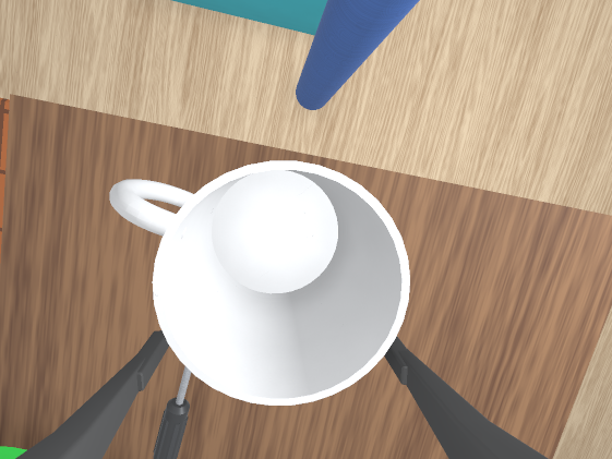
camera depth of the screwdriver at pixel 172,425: 21 centimetres.
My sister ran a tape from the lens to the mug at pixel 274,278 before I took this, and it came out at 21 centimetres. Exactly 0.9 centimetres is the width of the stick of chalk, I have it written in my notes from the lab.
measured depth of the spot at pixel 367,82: 81 centimetres.
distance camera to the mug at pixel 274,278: 21 centimetres.
